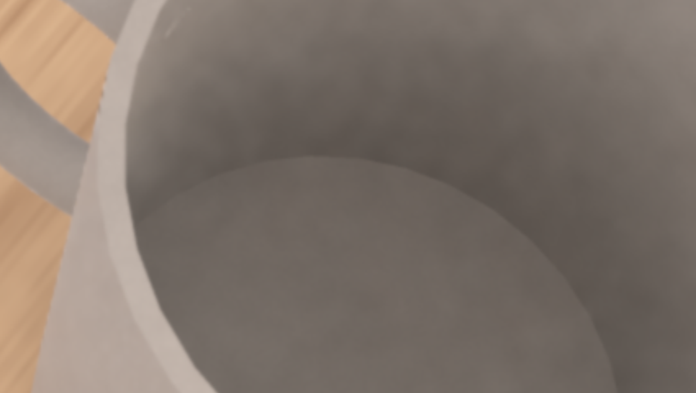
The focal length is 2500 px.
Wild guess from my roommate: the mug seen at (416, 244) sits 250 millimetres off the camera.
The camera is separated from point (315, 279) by 368 millimetres.
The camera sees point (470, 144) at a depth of 365 millimetres.
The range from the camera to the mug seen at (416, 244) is 373 millimetres.
